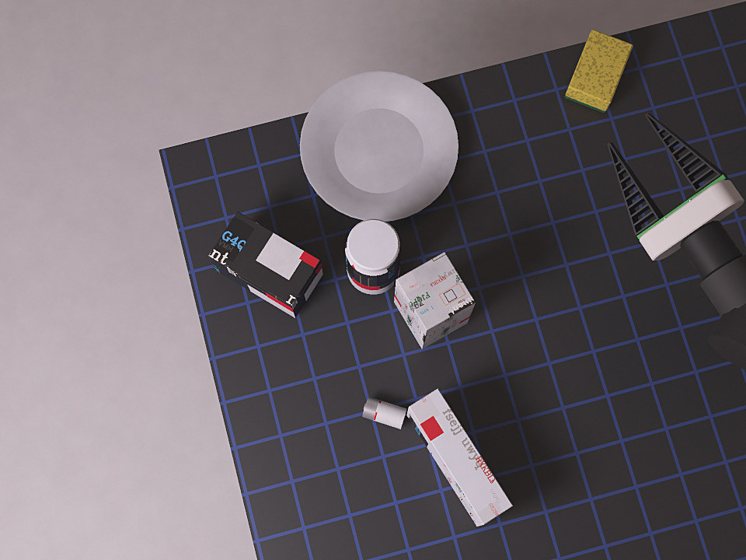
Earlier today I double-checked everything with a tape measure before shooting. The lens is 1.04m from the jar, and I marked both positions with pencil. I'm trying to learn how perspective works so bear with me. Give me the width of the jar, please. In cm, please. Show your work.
Depth ≈ 104.0 cm (from the question)
Opposite edges: (346, 256), (400, 256)
Size in pixels = 400 - 346 = 54 px
Focal length ≈ 1180 px
True size = depth · size in pixels / focal length = 104.0 · 54 / 1180 = 4.8 cm
